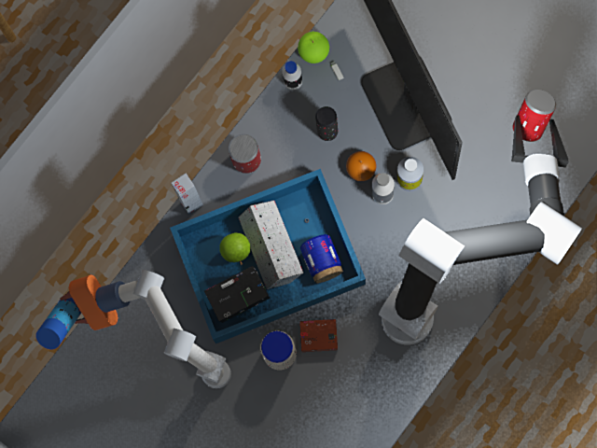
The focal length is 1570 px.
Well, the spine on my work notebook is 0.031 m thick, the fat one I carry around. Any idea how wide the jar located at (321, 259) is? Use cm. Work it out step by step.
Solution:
Depth ~ 385.3 cm
Edge pixels: (307, 264), (336, 252)
Span in pixels = sqrt((336 - 307)**2 + (264 - 252)**2) = 31 px
Real span = depth * span in pixels / focal length = 385.3 * 31 / 1570 = 7.6 cm
